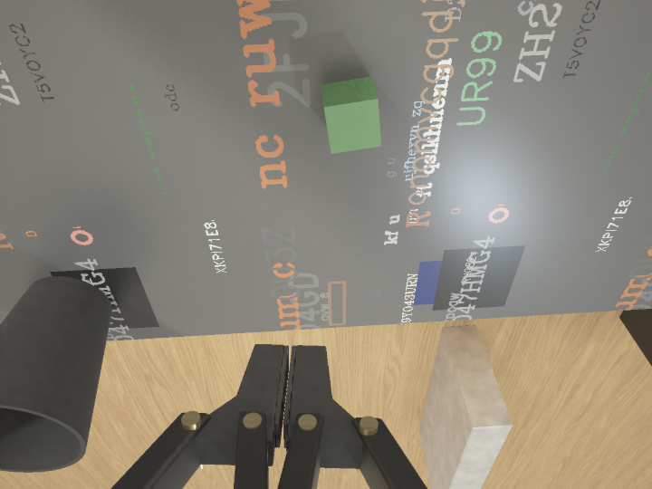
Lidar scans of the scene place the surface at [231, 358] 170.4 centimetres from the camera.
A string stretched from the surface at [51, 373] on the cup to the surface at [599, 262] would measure 35.9 centimetres.
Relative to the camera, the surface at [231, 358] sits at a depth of 170.4 centimetres.
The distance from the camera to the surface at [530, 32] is 22.6 centimetres.
